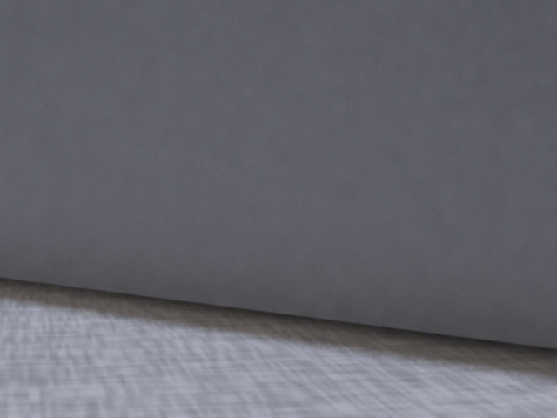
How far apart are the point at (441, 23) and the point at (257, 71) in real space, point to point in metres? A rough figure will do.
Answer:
~0.06 metres.
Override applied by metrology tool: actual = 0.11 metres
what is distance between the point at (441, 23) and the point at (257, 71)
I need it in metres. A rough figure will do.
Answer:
0.11 metres.
